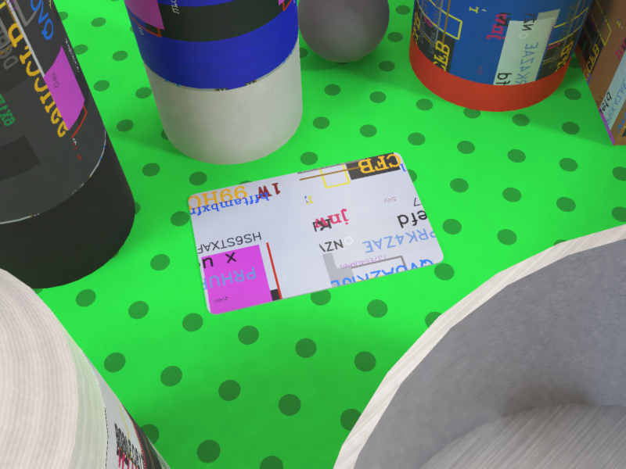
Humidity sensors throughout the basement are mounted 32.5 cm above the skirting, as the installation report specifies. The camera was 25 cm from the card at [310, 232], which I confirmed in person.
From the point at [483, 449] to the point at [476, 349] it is 7 cm.
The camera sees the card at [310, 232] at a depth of 25 cm.
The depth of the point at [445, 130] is 27.8 cm.
